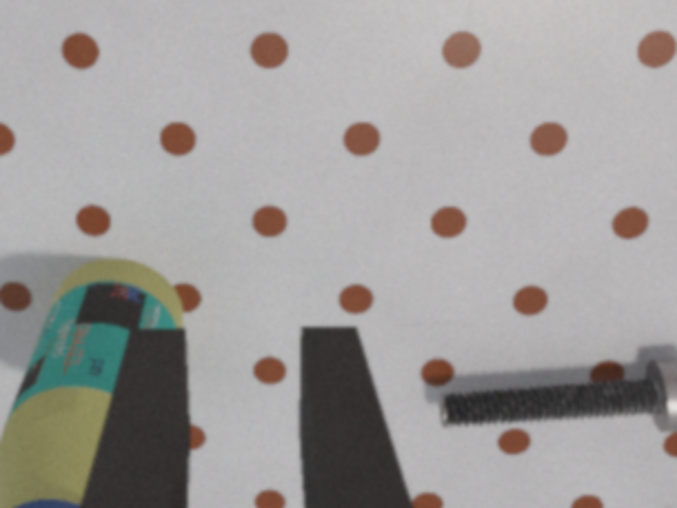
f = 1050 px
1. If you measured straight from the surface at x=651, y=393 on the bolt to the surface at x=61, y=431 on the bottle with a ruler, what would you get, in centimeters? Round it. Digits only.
19
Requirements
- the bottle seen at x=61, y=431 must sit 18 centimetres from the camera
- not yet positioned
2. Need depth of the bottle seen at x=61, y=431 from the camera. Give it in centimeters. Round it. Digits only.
25
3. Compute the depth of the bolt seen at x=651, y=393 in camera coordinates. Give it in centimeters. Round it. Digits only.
35
